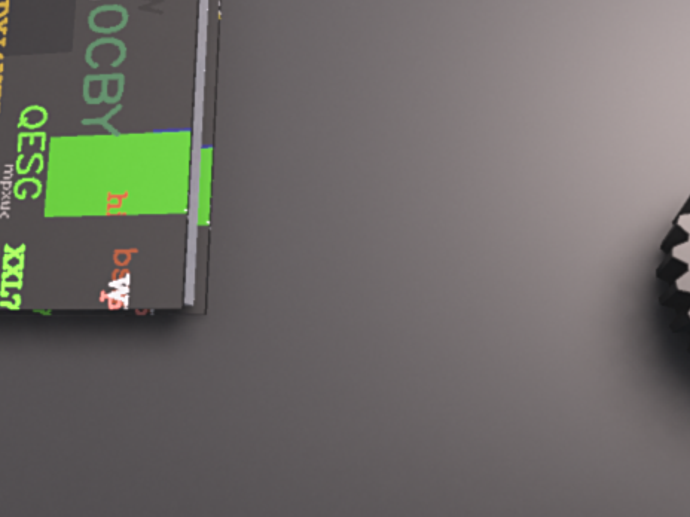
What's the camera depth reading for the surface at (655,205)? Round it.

14 cm

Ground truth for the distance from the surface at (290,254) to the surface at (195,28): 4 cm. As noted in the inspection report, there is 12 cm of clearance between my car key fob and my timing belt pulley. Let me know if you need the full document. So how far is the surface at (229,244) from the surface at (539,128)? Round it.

5 cm

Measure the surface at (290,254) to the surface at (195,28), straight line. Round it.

4 cm

